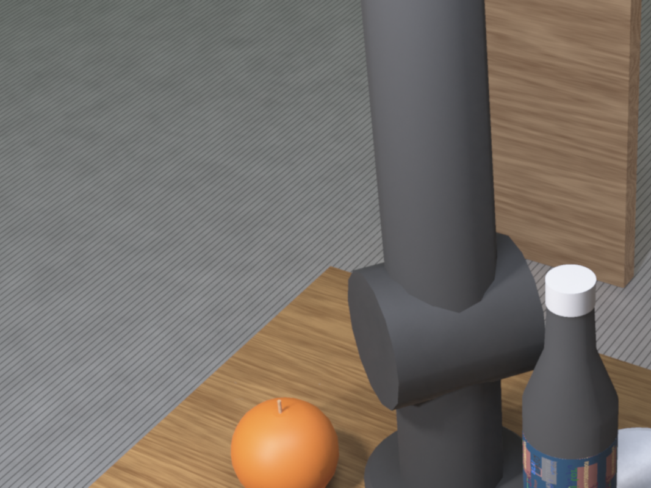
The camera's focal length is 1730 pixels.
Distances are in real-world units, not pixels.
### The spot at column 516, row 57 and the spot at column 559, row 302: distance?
~142.7 centimeters.

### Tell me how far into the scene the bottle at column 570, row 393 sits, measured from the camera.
~105.6 centimeters.

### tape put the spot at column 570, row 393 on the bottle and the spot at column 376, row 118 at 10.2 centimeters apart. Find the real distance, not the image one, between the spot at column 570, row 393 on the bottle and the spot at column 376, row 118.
10.2 centimeters.

